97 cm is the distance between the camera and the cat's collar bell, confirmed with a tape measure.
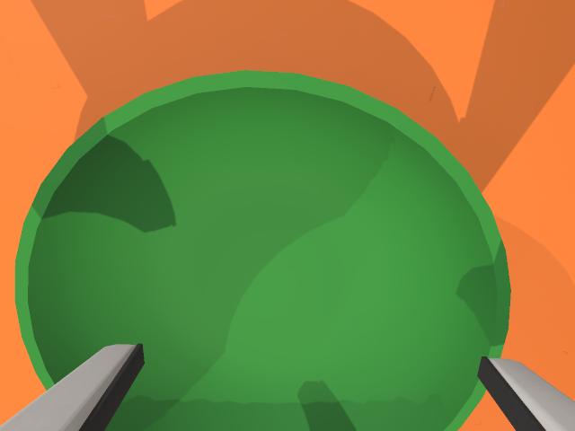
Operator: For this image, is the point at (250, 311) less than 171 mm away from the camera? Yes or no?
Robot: Yes.
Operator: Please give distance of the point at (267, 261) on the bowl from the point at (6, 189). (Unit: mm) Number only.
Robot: 83
